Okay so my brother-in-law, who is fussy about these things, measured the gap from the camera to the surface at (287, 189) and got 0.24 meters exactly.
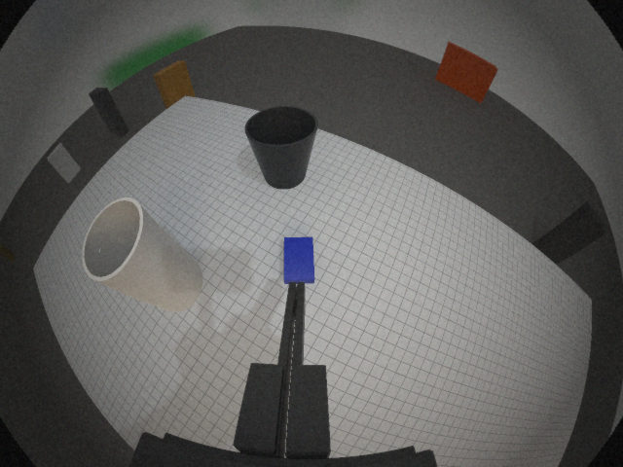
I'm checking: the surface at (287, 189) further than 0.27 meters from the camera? No.
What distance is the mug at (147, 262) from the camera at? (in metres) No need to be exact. 0.11
